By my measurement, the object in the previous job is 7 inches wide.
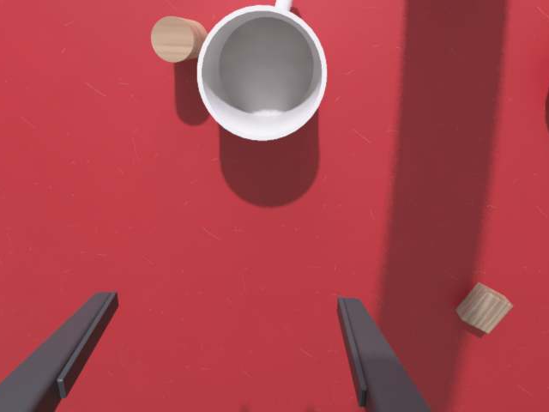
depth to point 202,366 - 19 inches.
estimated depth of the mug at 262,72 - 15 inches.
